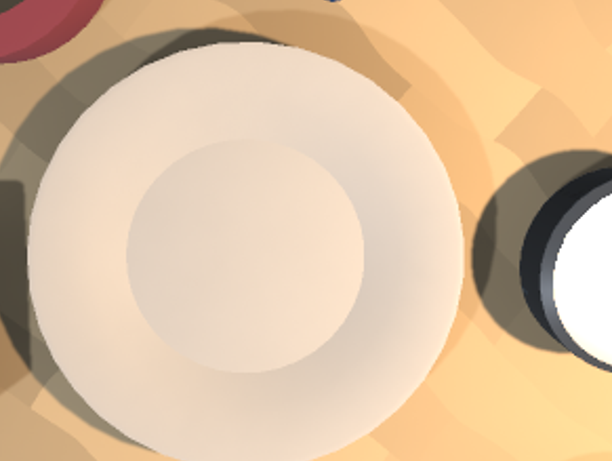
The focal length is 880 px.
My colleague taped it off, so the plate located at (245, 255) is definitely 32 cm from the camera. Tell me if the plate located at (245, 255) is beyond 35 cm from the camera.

no

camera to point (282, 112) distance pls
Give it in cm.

31 cm.

